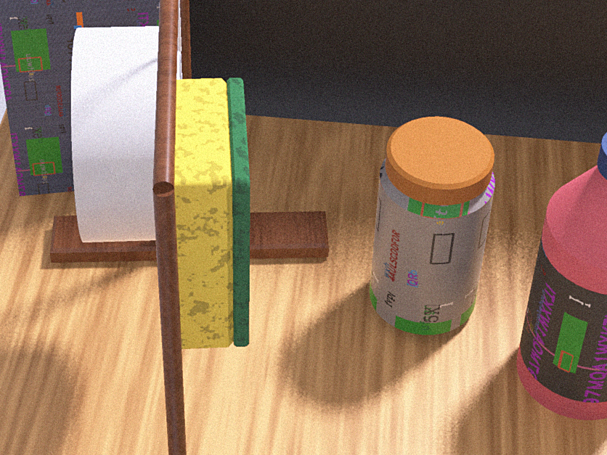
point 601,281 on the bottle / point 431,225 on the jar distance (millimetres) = 92
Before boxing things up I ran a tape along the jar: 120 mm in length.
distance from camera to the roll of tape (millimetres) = 610
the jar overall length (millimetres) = 120
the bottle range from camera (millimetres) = 656
